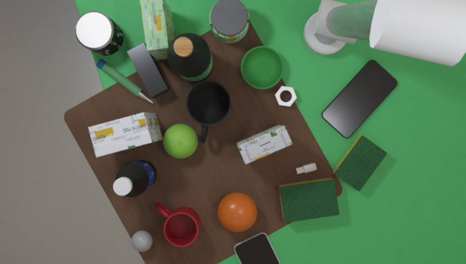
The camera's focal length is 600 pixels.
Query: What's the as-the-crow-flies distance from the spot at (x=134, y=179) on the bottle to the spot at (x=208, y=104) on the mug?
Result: Approximately 255 mm.
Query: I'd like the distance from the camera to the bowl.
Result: Approximately 1244 mm.
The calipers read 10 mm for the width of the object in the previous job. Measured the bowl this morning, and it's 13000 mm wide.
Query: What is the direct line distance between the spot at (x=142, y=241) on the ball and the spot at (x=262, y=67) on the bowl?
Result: Approximately 429 mm.
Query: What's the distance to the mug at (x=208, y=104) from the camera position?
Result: Approximately 1246 mm.
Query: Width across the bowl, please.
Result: It looks closer to 87 mm, so I'd double-check that 13000 mm.
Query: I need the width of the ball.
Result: Approximately 41 mm.
